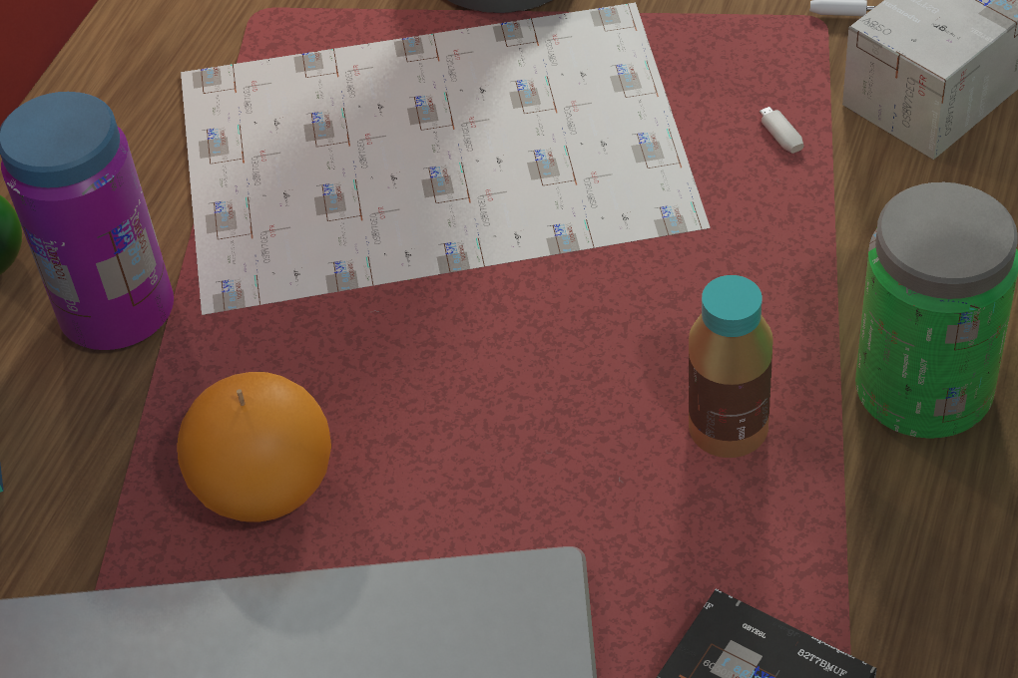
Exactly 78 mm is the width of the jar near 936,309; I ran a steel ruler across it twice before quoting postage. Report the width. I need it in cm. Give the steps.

Physical size ≈ 7.8 cm (as stated)
No estimate is needed, so the answer is 7.8 cm.
